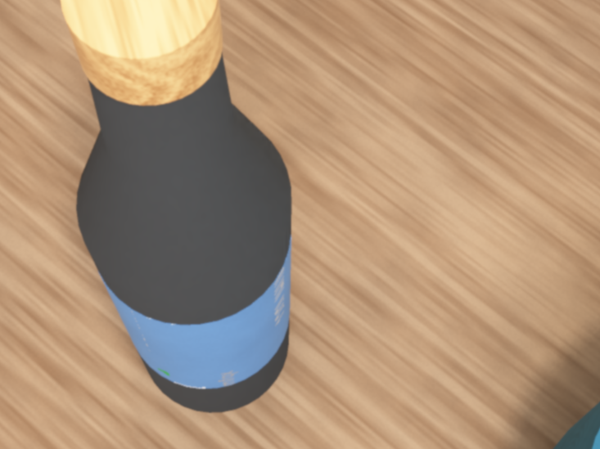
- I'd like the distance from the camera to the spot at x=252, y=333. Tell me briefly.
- About 30.9 cm.
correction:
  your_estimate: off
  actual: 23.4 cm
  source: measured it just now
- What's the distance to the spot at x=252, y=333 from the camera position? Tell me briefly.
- Depth: 23.4 cm.
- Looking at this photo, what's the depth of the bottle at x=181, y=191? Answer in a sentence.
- The camera is 17.5 cm from the bottle at x=181, y=191.
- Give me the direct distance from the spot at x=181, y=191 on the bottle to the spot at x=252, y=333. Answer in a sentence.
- I get 6.8 cm.
